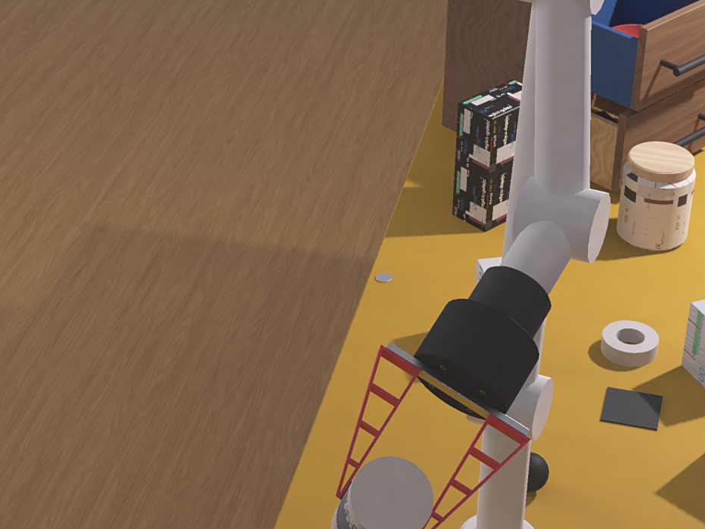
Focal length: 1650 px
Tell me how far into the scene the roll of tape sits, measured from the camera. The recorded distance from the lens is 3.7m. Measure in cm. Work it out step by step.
Depth ≈ 370.0 cm (as stated)
Answer: 370.0 cm
